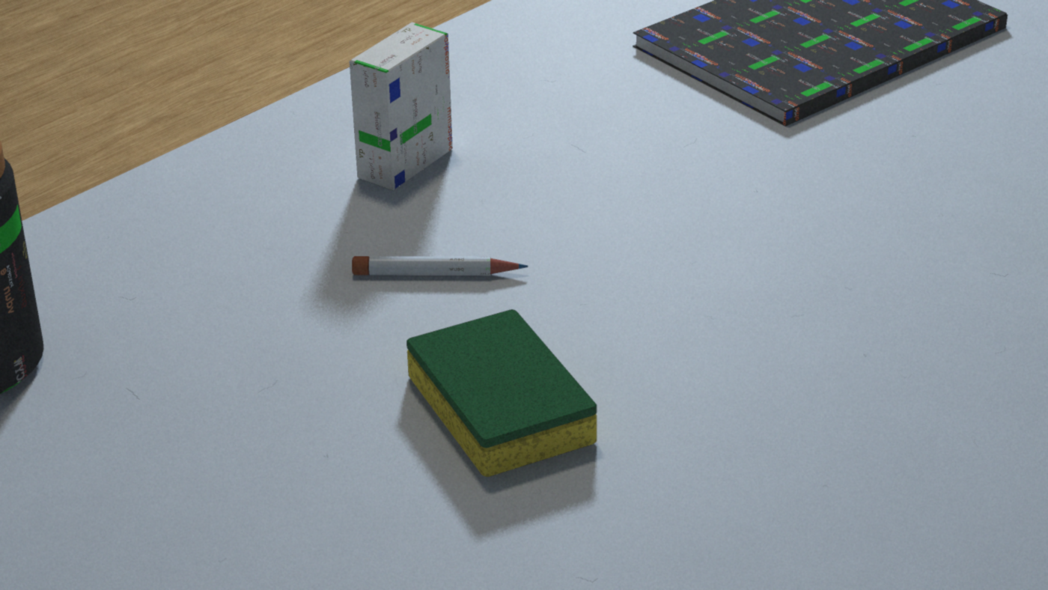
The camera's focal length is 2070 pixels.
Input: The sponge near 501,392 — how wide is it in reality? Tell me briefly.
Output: Close to 7.4 centimeters.
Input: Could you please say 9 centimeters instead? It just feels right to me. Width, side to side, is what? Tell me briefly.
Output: The sponge near 501,392: about 7.4 centimeters.
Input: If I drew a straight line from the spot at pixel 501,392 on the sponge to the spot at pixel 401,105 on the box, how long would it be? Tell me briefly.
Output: Somewhere around 27.8 centimeters.
